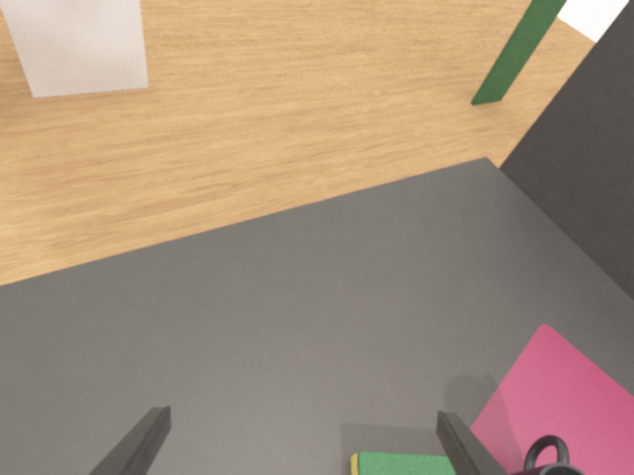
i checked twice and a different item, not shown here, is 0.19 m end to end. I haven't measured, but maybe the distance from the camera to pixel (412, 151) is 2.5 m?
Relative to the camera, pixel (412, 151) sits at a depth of 2.188 m.
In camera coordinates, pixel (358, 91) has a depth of 2.44 m.
